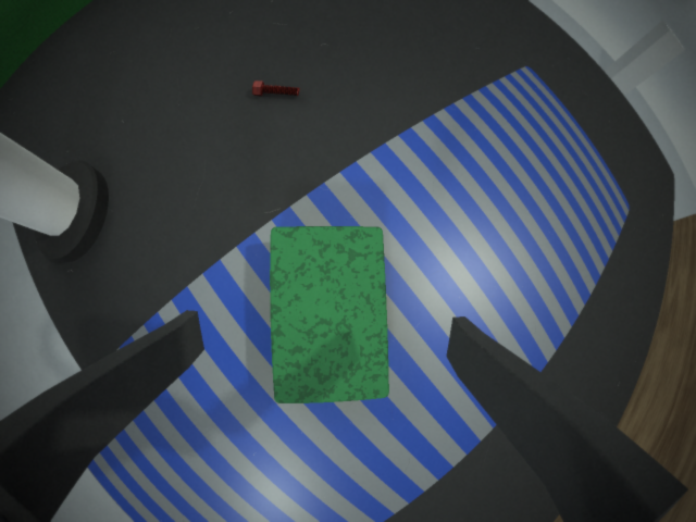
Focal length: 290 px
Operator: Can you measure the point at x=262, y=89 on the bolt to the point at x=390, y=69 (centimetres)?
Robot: 12.7cm.
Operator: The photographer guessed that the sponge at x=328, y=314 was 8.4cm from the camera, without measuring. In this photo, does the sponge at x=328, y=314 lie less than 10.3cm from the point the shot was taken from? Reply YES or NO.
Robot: NO.
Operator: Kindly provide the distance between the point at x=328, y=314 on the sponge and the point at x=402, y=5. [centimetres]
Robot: 38.2cm.
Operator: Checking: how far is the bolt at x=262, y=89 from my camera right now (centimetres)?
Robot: 21.5cm.
